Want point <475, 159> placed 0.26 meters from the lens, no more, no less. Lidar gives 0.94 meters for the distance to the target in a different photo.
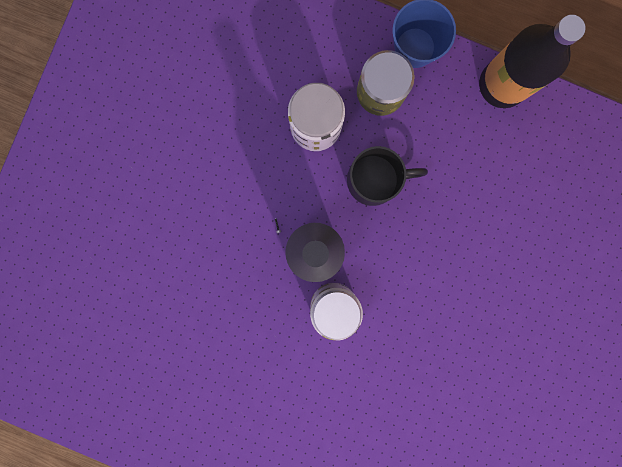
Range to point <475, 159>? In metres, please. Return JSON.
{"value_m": 1.152}
